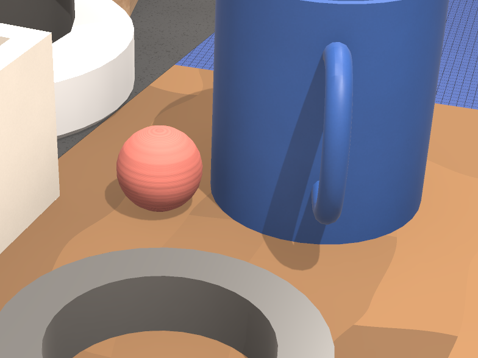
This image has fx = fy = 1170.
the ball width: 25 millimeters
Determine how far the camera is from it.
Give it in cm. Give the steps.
Real span ≈ 2.5 cm (as stated)
Edge pixels: (116, 168), (202, 168)
Span in pixels = 202 − 116 = 86 px
Depth = focal length × real span ÷ span in pixels = 1170 × 2.5 ÷ 86 = 34.0 cm
